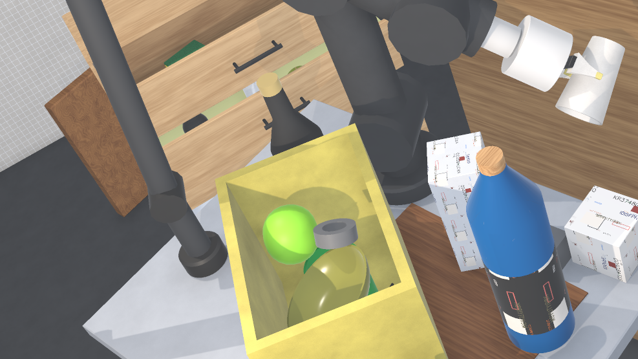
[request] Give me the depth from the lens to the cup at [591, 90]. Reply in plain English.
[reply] The cup at [591, 90] sits 51.1 inches from the camera.
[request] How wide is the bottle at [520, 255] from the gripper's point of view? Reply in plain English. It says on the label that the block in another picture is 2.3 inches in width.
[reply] The span of the bottle at [520, 255] from edge to edge is 3.4 inches.
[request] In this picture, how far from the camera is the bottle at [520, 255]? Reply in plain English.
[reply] The bottle at [520, 255] sits 44.4 inches from the camera.
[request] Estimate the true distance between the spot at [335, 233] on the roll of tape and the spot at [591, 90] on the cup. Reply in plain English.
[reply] Taking depth into account, the spot at [335, 233] on the roll of tape and the spot at [591, 90] on the cup are 14.9 inches apart.
